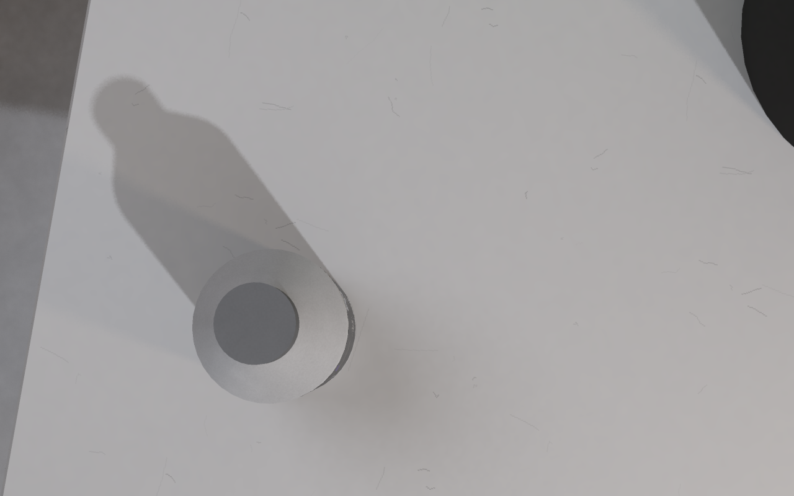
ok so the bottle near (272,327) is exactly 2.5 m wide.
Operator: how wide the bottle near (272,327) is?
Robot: I think there's been a mix-up: it looks like 2.5 in, not 2.5 m.
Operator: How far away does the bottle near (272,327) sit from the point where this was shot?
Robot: around 14.3 in
